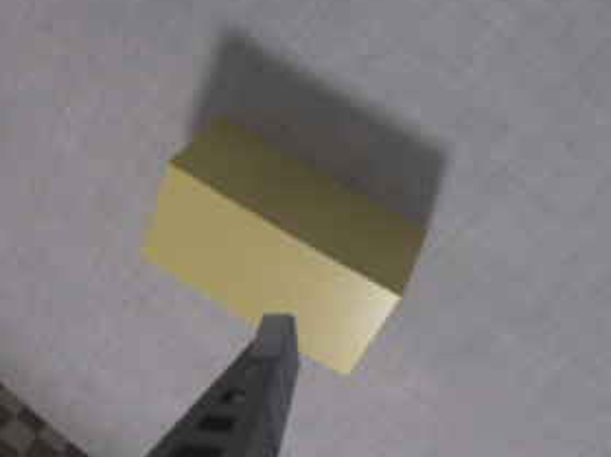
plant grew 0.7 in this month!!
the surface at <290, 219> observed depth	11.4 in.
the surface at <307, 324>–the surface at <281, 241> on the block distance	1.6 in.
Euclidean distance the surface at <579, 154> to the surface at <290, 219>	4.8 in.
